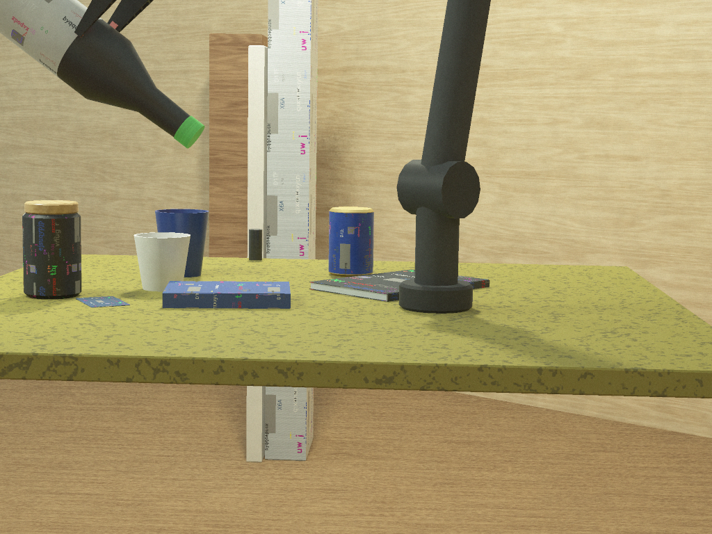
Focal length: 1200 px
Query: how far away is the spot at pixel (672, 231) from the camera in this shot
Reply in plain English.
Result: The spot at pixel (672, 231) is at a depth of 3.97 m.
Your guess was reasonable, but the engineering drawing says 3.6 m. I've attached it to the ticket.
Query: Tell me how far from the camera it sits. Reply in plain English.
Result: The camera is separated from the spot at pixel (672, 231) by 3.6 m.
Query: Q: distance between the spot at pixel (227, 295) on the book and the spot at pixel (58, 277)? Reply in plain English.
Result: As the crow flies, the spot at pixel (227, 295) on the book to the spot at pixel (58, 277) is 0.22 m.
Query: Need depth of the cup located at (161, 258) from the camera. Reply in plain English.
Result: Relative to the camera, the cup located at (161, 258) sits at a depth of 1.59 m.
